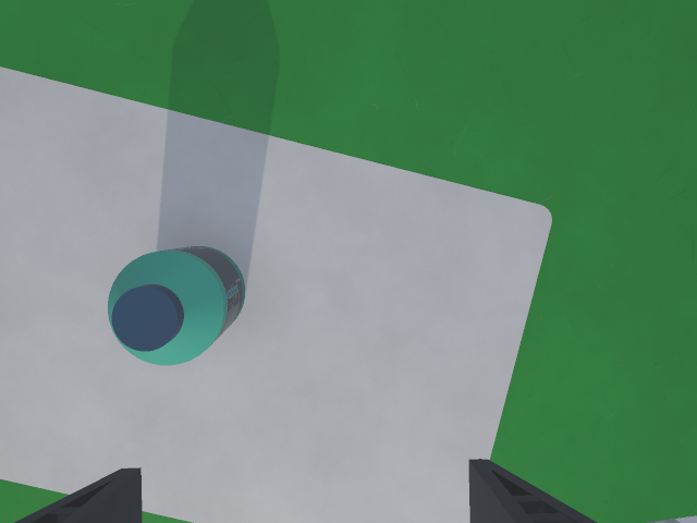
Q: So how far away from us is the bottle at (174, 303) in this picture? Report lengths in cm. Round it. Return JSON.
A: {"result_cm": 30}
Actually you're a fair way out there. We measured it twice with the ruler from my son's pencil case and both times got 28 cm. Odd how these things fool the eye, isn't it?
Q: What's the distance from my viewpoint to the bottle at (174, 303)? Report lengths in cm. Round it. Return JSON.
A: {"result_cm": 28}
